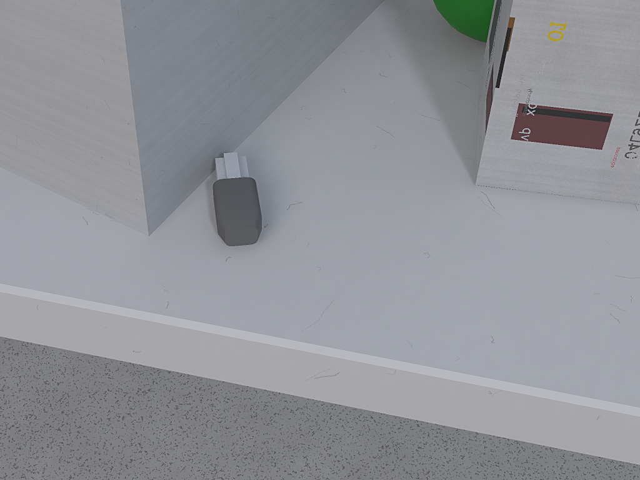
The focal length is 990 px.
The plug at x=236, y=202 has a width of 0.6 in.
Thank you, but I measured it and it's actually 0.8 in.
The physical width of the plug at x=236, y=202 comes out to 0.8 in.
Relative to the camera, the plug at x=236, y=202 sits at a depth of 17.9 in.
